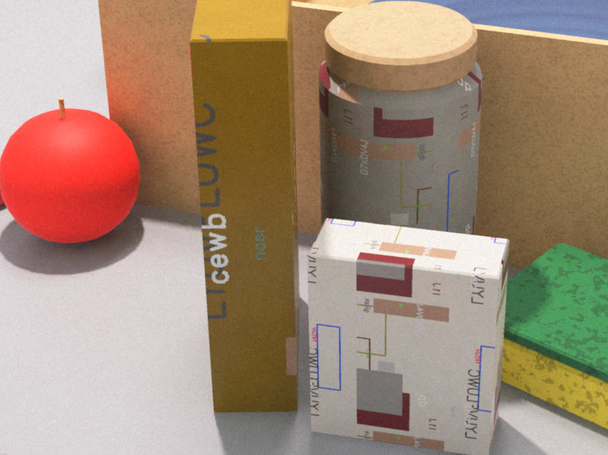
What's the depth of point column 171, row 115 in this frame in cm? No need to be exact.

The distance from the camera to point column 171, row 115 is 73 centimetres.

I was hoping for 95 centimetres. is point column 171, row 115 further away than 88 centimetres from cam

no

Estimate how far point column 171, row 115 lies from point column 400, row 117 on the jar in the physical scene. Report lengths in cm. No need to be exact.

The straight-line distance between point column 400, row 117 on the jar and point column 171, row 115 is 17 centimetres.

